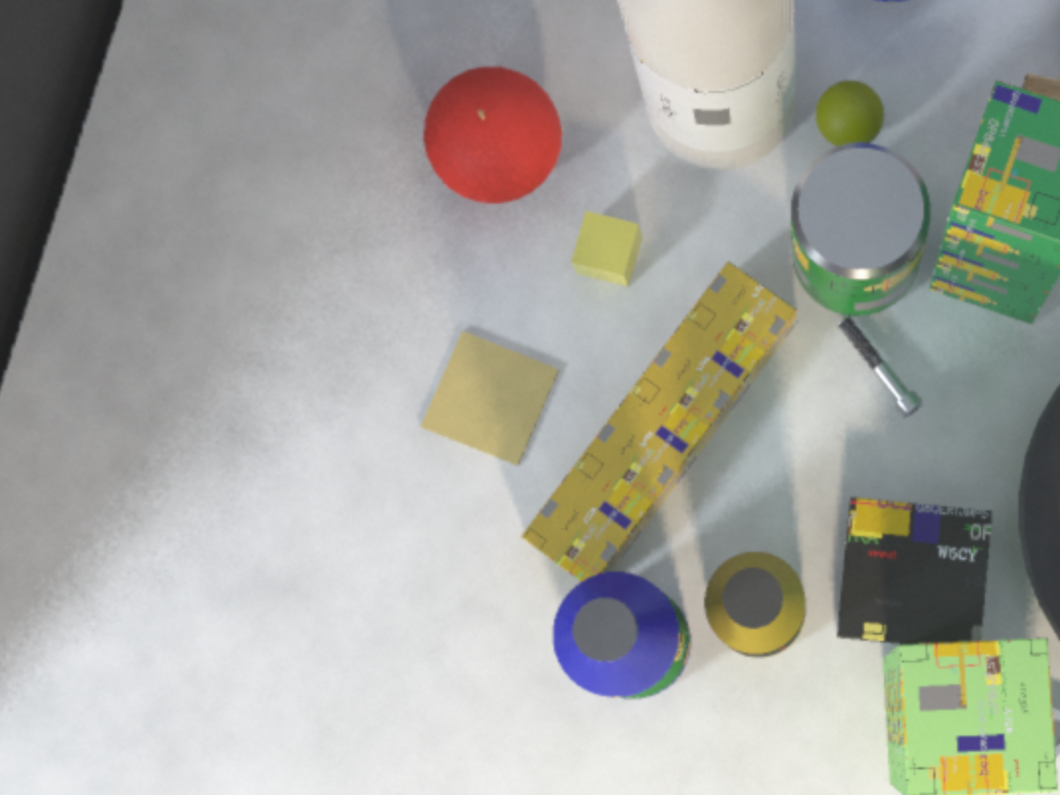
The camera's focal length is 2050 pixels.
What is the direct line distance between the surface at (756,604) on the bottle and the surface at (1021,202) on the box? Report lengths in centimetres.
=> 24 centimeters
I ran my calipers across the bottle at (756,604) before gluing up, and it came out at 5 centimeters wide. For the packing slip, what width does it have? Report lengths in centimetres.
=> 5 centimeters
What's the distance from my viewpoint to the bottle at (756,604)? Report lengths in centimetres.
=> 101 centimeters
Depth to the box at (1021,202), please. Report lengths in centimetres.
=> 97 centimeters
